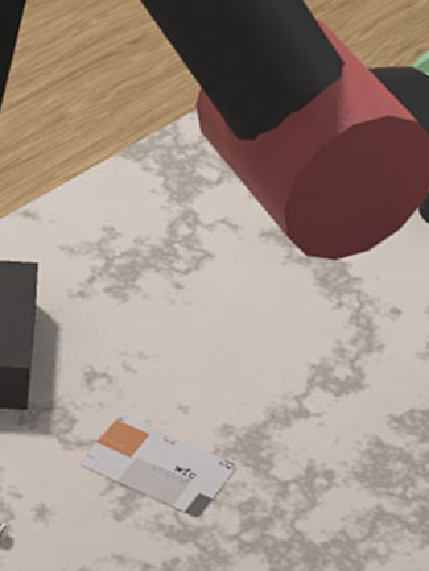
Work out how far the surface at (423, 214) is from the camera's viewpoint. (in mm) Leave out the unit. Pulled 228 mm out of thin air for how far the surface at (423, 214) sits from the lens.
1667
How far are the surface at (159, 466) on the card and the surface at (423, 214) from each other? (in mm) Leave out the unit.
332
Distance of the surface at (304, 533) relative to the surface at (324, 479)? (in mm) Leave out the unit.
50
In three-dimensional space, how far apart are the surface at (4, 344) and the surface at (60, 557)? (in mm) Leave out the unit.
158
